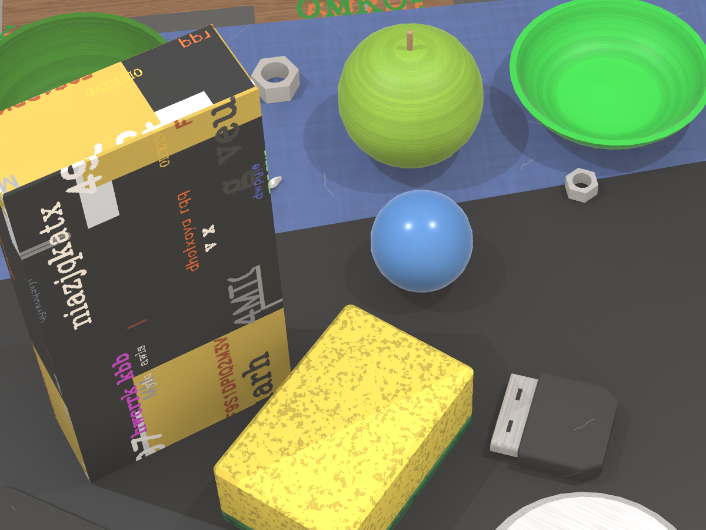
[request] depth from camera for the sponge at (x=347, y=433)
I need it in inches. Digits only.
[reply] 25.8
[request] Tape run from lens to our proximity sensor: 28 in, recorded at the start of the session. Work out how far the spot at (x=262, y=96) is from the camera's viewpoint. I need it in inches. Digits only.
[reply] 31.8
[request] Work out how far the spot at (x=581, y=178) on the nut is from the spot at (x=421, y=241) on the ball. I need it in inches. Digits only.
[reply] 3.9
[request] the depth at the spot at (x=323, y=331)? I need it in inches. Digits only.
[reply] 28.7
